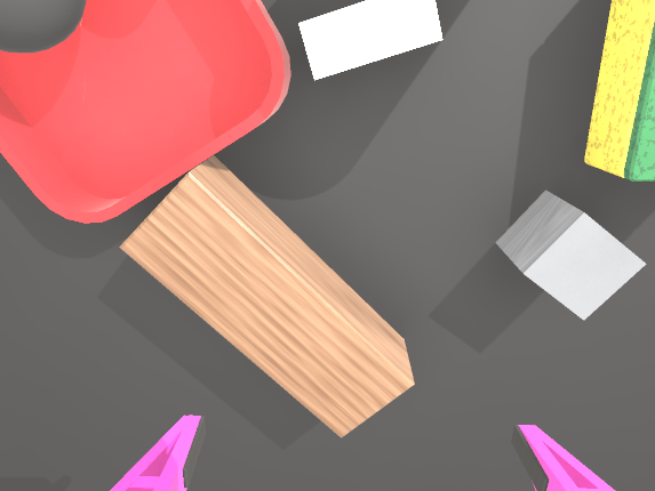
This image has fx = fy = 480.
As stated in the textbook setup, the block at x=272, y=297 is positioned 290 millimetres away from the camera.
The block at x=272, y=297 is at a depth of 290 millimetres.
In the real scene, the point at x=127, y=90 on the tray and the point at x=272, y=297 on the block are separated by 161 millimetres, point to point.
